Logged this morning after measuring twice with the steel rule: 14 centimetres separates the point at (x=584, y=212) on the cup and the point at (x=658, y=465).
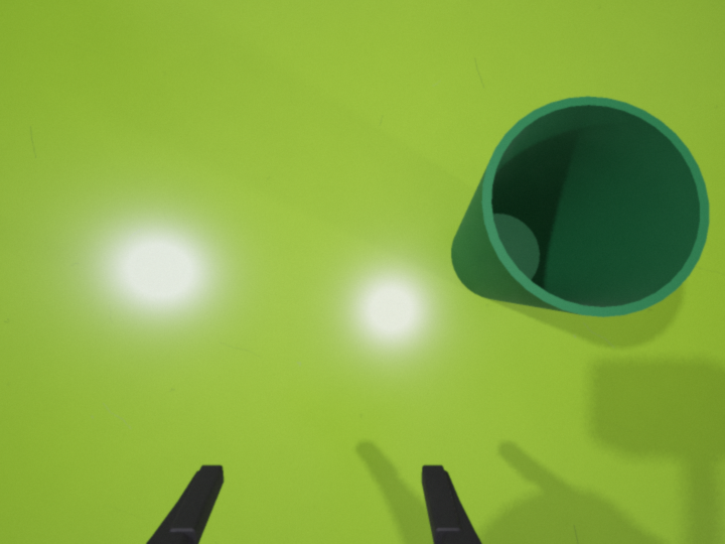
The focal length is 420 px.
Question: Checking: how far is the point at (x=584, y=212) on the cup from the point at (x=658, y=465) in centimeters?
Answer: 14 centimetres

